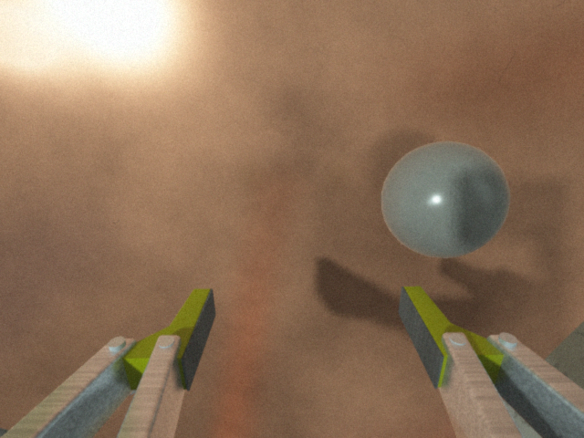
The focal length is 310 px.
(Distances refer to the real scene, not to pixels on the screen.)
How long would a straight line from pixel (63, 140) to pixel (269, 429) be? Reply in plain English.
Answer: The direct distance between pixel (63, 140) and pixel (269, 429) works out to 11.7 inches.
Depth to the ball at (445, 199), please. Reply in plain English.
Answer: In camera coordinates, the ball at (445, 199) has a depth of 5.9 inches.
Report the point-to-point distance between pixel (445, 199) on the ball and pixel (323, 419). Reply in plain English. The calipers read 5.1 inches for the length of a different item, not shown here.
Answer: As the crow flies, pixel (445, 199) on the ball to pixel (323, 419) is 9.8 inches.
